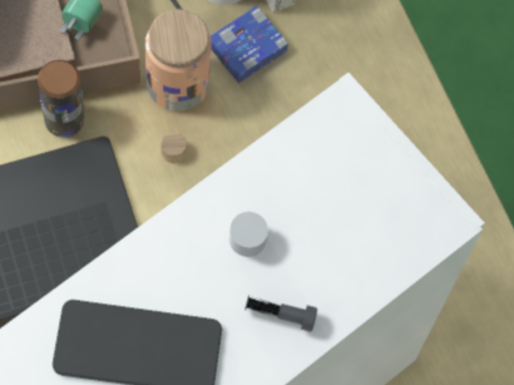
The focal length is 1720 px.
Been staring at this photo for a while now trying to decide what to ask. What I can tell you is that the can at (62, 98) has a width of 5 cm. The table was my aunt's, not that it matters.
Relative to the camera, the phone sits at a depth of 165 cm.
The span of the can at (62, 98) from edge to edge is 5 cm.
